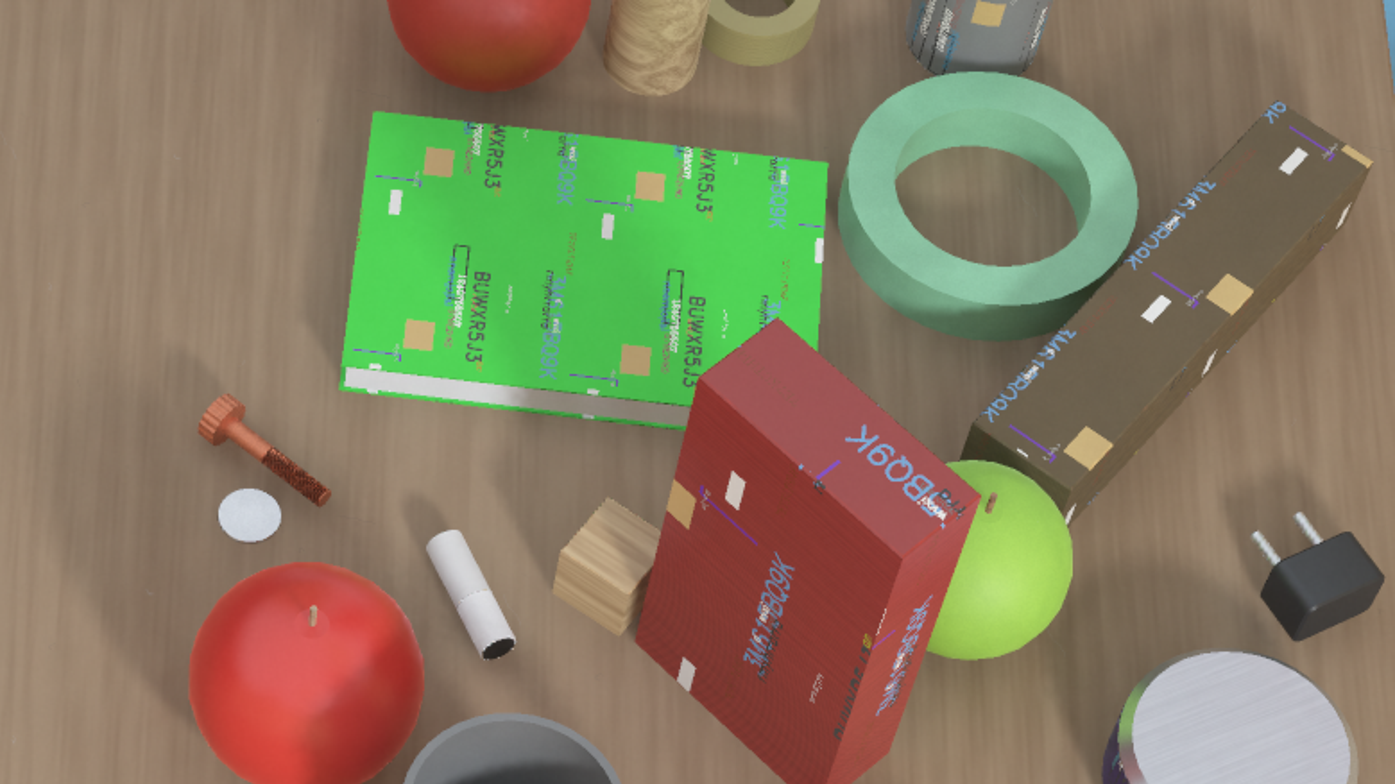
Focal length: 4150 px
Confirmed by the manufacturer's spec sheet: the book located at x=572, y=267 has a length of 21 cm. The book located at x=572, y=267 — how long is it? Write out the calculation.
True size = 21.0 cm (as stated)
No estimate is needed, so the answer is 21.0 cm.
